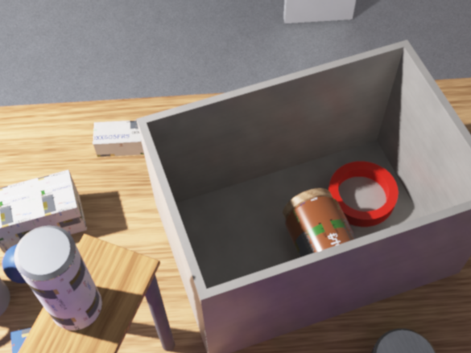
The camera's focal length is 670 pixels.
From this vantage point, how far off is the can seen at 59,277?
574 millimetres from the camera.
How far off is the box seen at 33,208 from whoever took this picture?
963 millimetres, roughly.
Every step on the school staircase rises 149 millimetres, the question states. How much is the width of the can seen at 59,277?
About 51 millimetres across.
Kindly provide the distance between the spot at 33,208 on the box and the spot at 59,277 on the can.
roughly 413 millimetres
